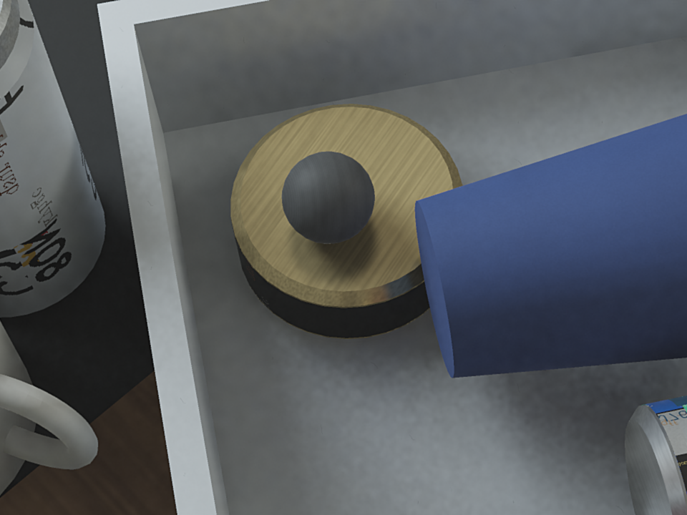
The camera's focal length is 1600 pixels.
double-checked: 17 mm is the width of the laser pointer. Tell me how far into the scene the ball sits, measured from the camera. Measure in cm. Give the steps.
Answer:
Actual span ~ 3.2 cm
Opposite edges: (282, 197), (374, 197)
Span in the image = 374 - 282 = 92 px
Depth = focal length * actual span / span in the image = 1600 * 3.2 / 92 = 55.7 cm
